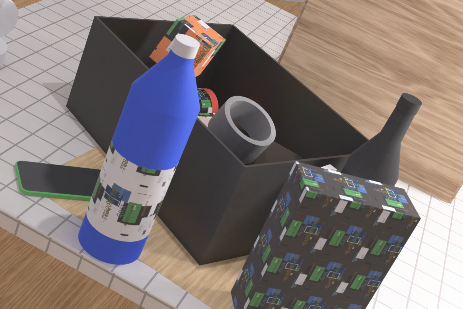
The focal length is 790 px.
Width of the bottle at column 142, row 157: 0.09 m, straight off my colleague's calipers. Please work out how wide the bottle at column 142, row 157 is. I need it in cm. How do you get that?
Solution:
True span = 9.0 cm (from the question)
There's nothing to calculate: the width is 9.0 cm.
